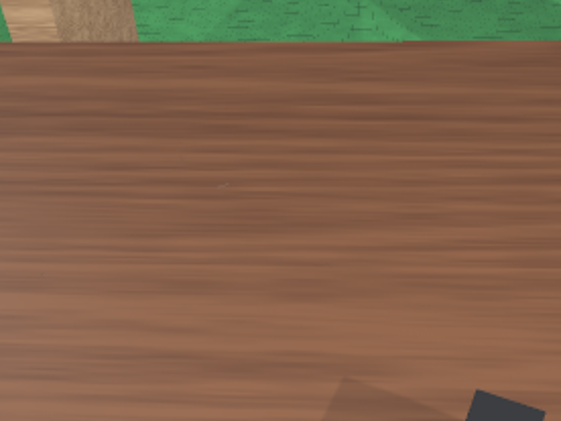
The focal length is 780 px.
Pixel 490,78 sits 22 inches from the camera.
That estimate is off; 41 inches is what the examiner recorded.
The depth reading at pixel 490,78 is 41 inches.
